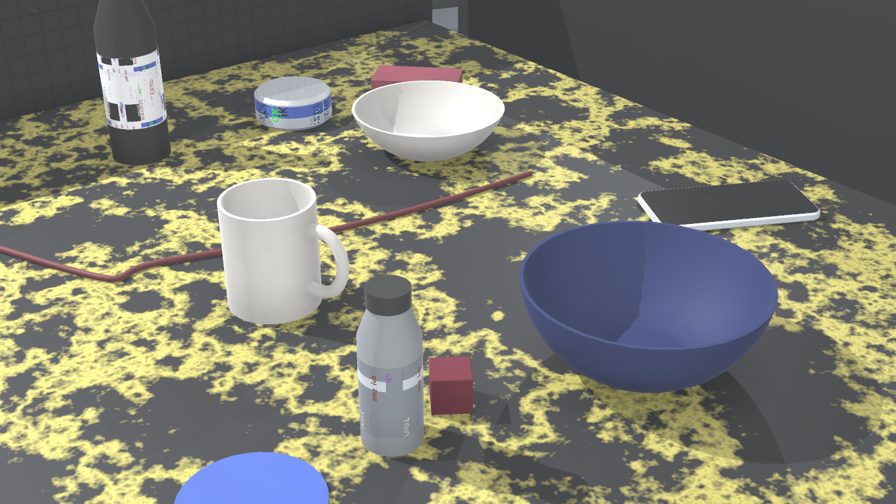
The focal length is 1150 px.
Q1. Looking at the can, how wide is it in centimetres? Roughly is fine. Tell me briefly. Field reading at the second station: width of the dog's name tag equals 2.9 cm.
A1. Close to 8 cm.

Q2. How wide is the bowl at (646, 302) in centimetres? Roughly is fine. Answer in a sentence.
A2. It's about 18 cm across.

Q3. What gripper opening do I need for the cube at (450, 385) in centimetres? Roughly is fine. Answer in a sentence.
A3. That'd be about 3 cm.

